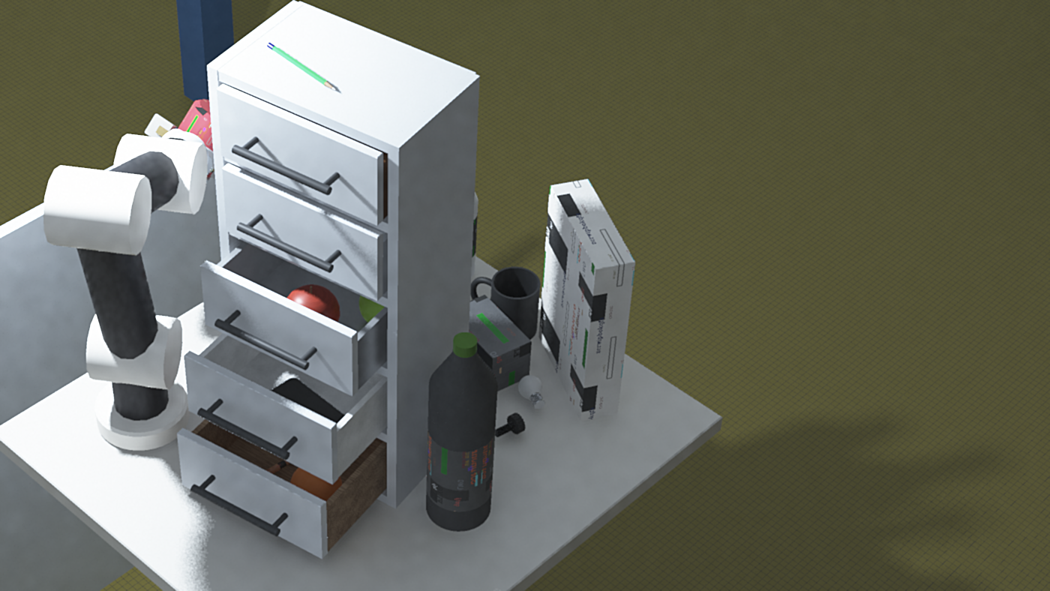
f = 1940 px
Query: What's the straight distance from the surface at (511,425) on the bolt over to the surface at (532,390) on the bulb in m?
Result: 0.07
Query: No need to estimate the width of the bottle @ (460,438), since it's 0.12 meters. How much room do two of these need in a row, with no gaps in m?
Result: 0.24
